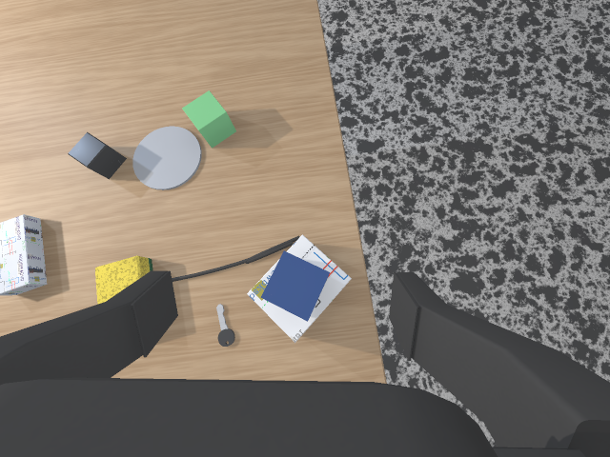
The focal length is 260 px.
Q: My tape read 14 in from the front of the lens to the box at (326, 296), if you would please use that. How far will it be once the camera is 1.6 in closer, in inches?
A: 12.4
